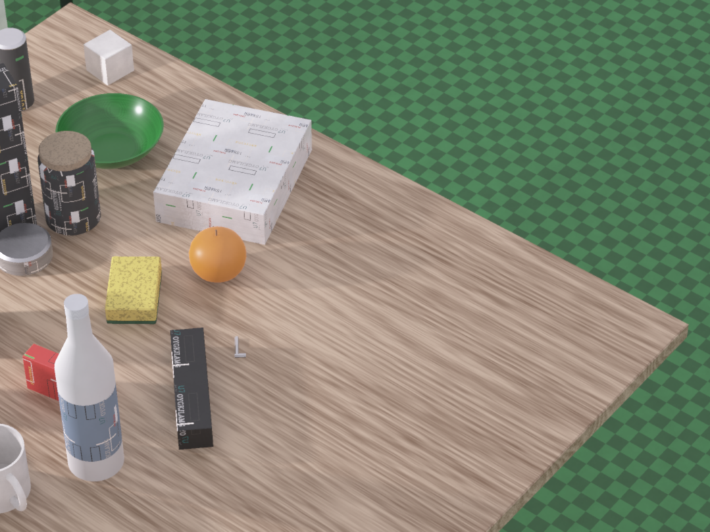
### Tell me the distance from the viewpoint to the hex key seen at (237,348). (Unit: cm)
about 315 centimeters

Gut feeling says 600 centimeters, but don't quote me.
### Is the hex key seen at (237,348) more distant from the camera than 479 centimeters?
no

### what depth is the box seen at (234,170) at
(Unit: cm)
about 334 centimeters

